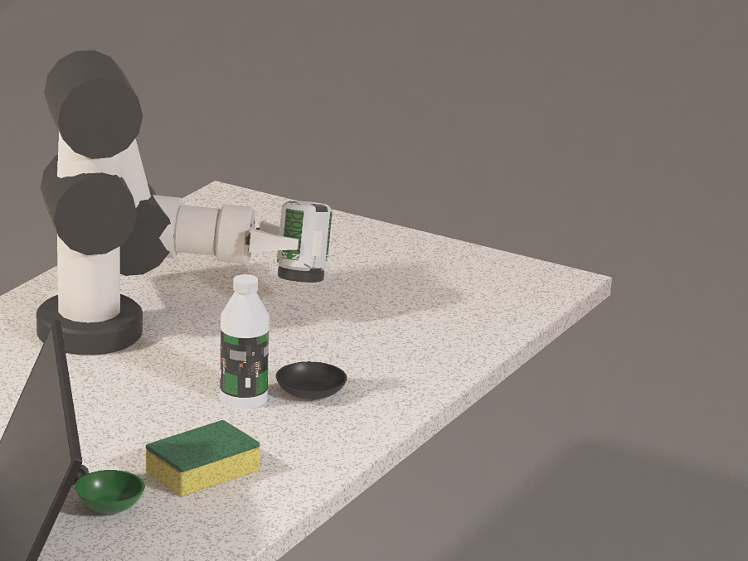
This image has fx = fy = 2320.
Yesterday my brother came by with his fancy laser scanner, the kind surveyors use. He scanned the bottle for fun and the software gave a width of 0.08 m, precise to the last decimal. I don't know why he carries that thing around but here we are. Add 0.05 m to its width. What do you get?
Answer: That would be 0.13 m.
